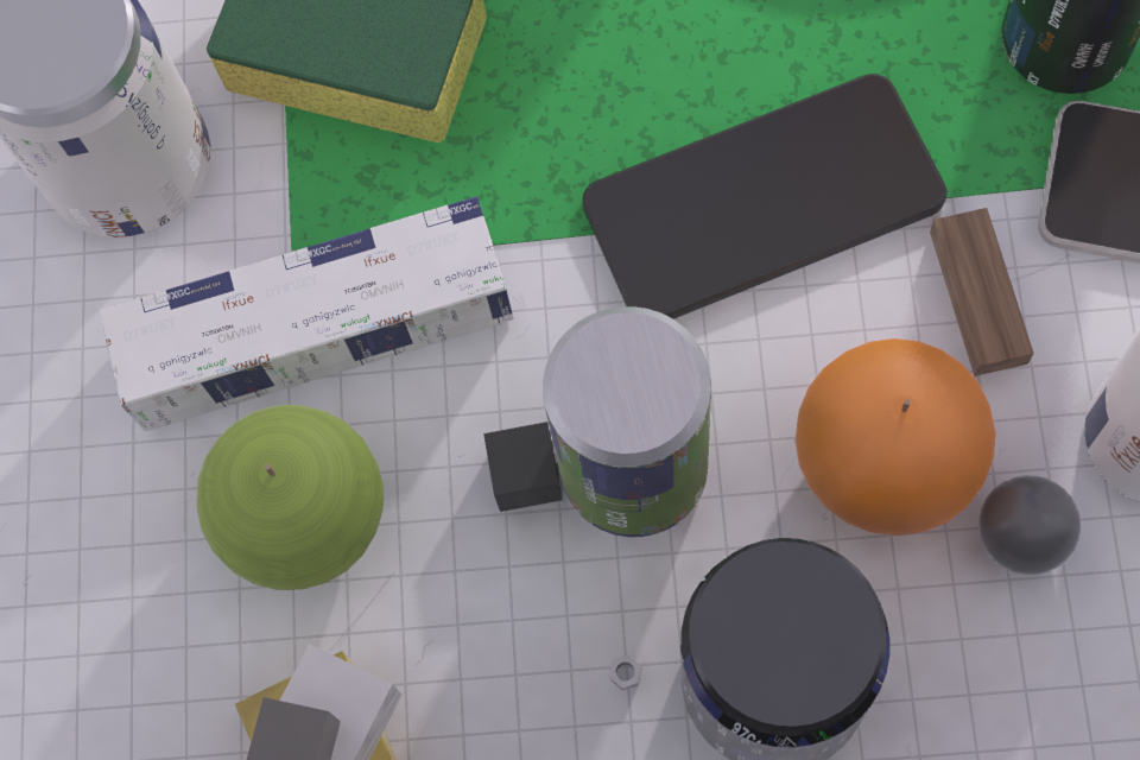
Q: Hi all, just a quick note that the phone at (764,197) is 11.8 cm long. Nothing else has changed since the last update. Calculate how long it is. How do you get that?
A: Physical size ≈ 11.8 cm (as stated)
Answer: 11.8 cm
